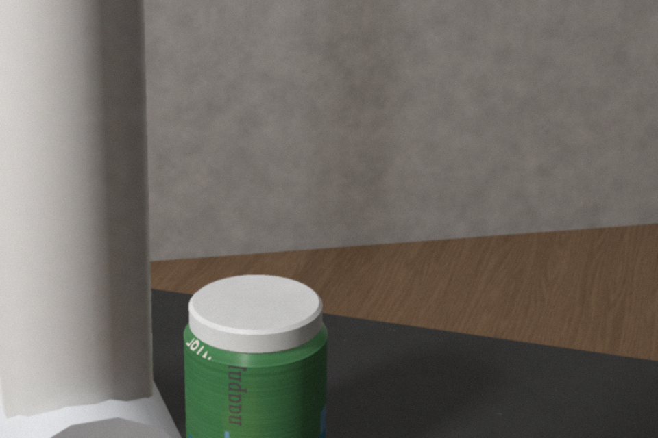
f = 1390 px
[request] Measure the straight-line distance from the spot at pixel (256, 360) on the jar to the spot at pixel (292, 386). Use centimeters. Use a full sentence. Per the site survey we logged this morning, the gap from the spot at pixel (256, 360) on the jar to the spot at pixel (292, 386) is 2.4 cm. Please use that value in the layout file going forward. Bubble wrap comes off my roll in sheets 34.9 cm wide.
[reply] Between the spot at pixel (256, 360) on the jar and the spot at pixel (292, 386), the distance is 2.4 cm.
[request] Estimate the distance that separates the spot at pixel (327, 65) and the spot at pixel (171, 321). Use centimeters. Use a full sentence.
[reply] Taking depth into account, the spot at pixel (327, 65) and the spot at pixel (171, 321) are 205.9 cm apart.
